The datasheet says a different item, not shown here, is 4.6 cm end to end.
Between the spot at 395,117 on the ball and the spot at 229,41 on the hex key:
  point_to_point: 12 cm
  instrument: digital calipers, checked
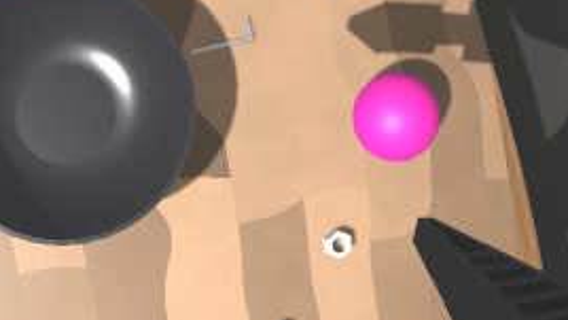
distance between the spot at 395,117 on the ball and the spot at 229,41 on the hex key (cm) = 12
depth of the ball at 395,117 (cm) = 36.2
